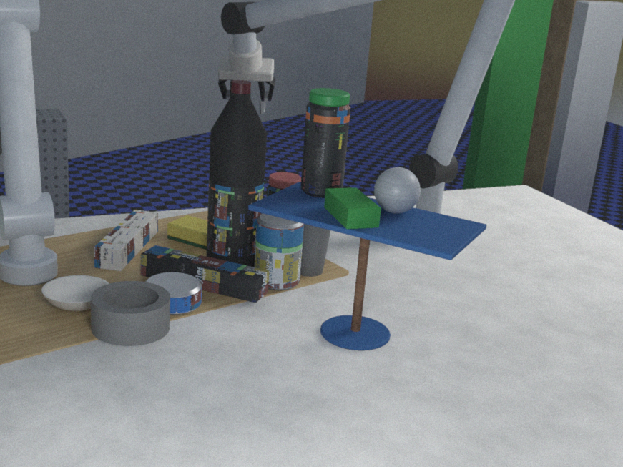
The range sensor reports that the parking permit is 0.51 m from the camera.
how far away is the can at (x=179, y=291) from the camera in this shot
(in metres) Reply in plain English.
The camera sees the can at (x=179, y=291) at a depth of 1.237 m.
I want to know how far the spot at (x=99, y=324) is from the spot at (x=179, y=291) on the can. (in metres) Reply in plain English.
In the real scene, the spot at (x=179, y=291) on the can and the spot at (x=99, y=324) are separated by 0.137 m, point to point.
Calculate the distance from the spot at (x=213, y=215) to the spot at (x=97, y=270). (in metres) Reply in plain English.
The segment joining the spot at (x=213, y=215) and the spot at (x=97, y=270) has a length of 0.208 m.
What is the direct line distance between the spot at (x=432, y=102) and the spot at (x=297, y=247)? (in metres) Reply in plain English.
The 3D distance between the spot at (x=432, y=102) and the spot at (x=297, y=247) comes to 5.601 m.
